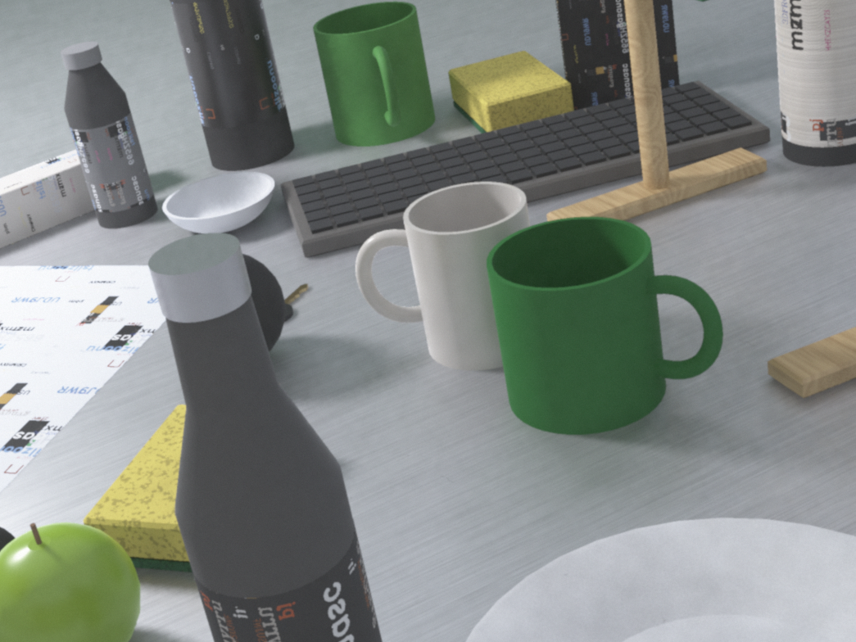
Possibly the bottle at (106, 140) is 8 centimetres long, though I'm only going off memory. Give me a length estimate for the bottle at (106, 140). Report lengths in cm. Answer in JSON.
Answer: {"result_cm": 15.1}
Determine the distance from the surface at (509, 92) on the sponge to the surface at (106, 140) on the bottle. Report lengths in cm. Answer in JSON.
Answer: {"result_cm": 33.1}
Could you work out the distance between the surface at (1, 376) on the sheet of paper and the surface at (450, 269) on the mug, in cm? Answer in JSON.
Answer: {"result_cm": 33.1}
